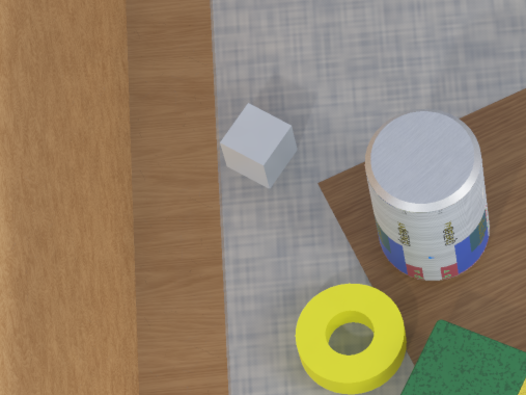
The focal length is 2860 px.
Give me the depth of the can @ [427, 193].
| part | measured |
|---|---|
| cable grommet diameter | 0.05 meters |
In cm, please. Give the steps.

True size ≈ 7.1 cm
Edges: (373, 204), (483, 185)
Size in the image = √((483 - 373)² + (204 - 185)²) = 112 px
Depth = focal length × true size / size in the image = 2860 × 7.1 / 112 = 181.3 cm
